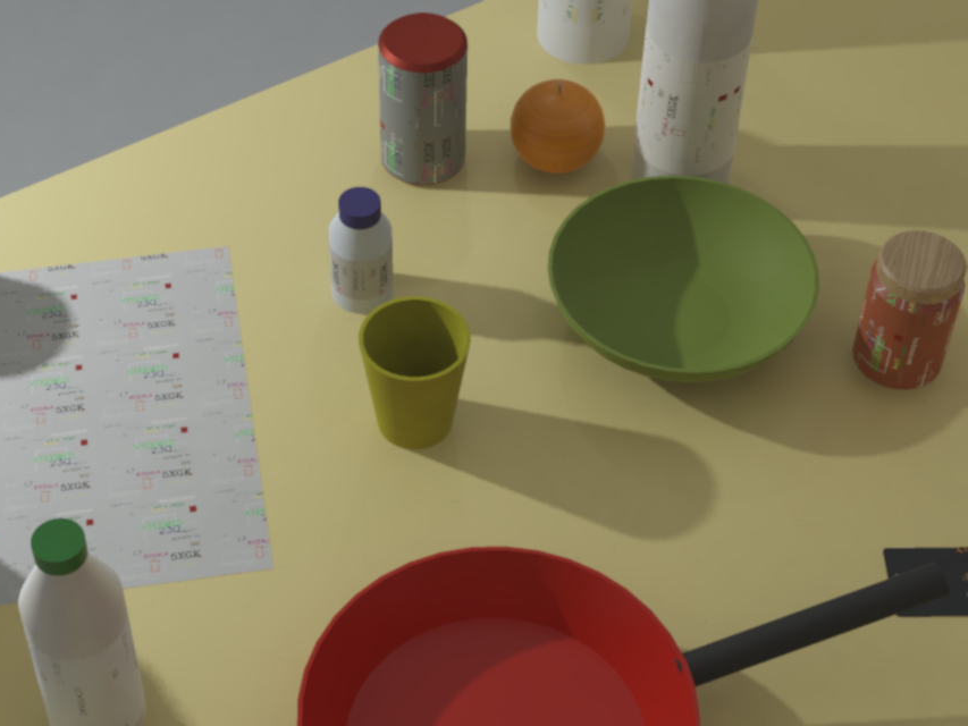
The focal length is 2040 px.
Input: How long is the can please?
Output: 132 mm
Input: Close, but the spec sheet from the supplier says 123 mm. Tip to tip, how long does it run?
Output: 123 mm
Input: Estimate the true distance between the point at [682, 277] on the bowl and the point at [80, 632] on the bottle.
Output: 528 mm
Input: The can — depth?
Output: 1398 mm
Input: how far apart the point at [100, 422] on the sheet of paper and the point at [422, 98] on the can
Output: 313 mm
